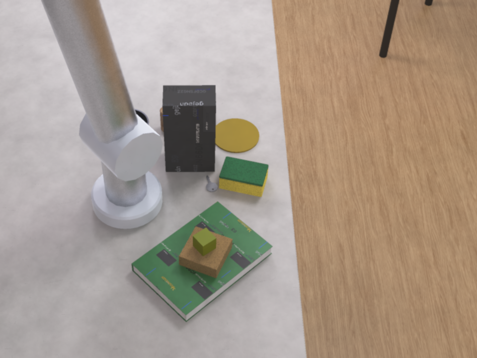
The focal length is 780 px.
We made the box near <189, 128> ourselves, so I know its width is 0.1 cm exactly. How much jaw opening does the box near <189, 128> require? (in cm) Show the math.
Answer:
0.1 cm can't be right, so I'll go by the picture.
Depth ≈ 149.2 cm
Edge pixels: (163, 128), (215, 128)
Size in pixels = 215 - 163 = 52 px
Real size = depth * size in pixels / focal length = 149.2 * 52 / 780 = 9.9 cm
